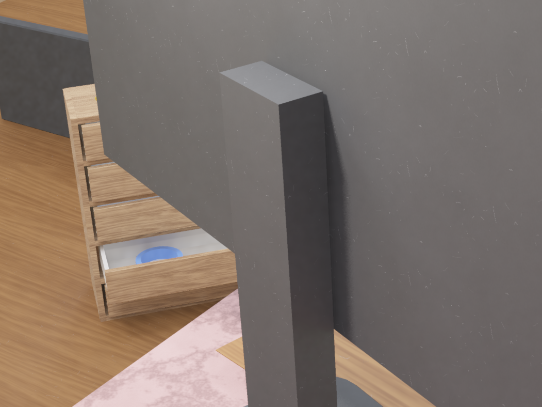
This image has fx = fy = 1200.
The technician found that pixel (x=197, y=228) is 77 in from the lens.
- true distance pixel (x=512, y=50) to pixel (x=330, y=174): 5 in
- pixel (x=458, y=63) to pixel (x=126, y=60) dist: 10.6 in
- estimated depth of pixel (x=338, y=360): 27.1 in
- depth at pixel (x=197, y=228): 77 in
